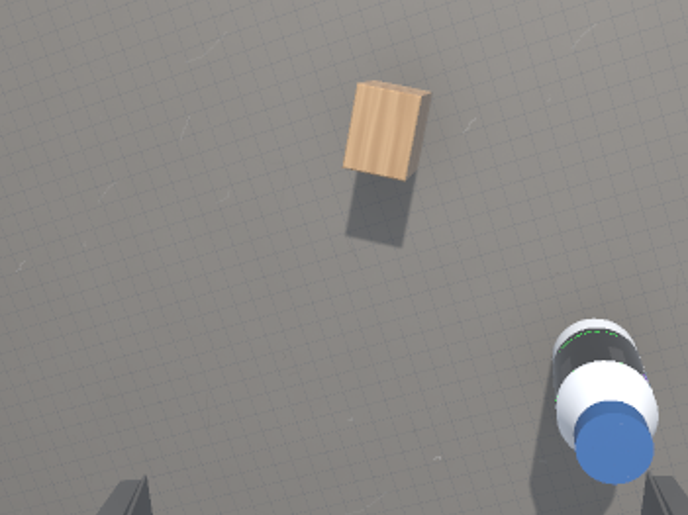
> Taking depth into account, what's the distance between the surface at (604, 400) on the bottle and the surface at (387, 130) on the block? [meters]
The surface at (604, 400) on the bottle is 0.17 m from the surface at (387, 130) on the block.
0.17 m
